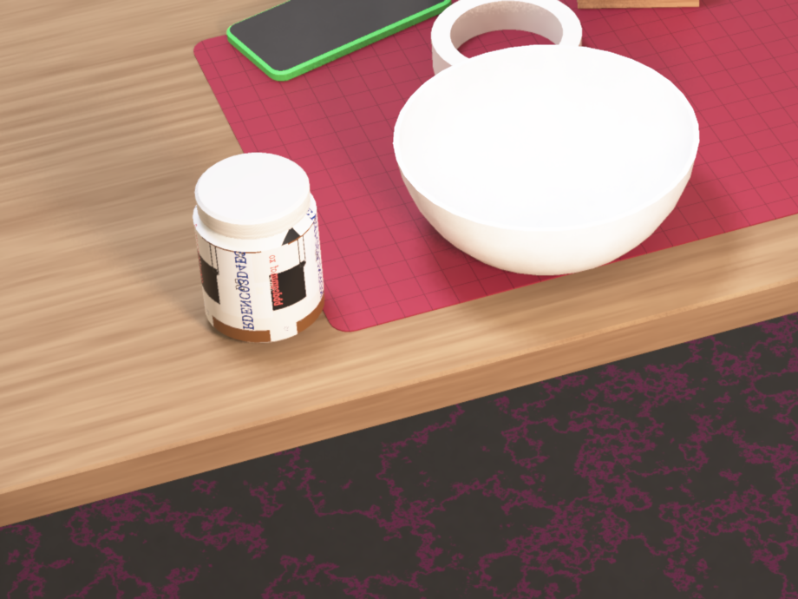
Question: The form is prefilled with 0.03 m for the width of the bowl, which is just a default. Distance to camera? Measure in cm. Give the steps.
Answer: Actual span ≈ 18.1 cm
Edges: (397, 160), (694, 160)
Apparent span = 694 − 397 = 297 px
Focal length ≈ 2810 px
Depth = focal length × actual span / apparent span = 2810 × 18.1 / 297 = 171.2 cm
